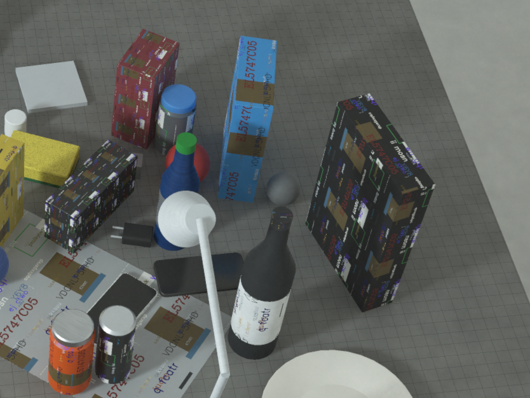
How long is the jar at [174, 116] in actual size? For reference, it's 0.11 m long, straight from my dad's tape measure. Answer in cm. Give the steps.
Physical size = 11.0 cm (from the question)
There's nothing to calculate: the length is 11.0 cm.
